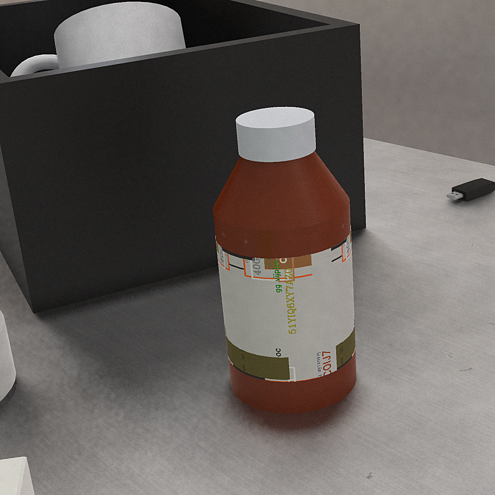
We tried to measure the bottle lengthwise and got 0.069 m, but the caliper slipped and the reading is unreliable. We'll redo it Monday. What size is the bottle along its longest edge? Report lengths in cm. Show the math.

Depth ~ 35.7 cm
Edges: (276, 107), (291, 413)
Apparent size = sqrt((291 - 276)**2 + (413 - 107)**2) = 306 px
Focal length ~ 900 px
Physical size = depth * apparent size / focal length = 35.7 * 306 / 900 = 12.1 cm
